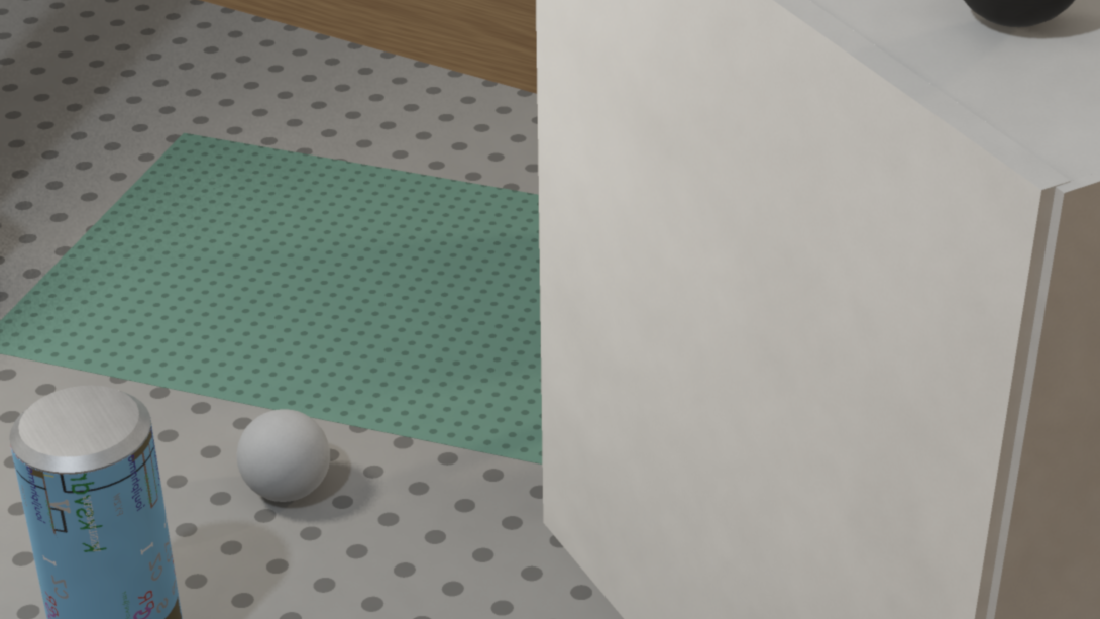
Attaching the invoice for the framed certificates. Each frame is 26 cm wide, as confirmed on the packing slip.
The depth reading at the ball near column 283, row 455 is 92 cm.
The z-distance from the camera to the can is 78.1 cm.
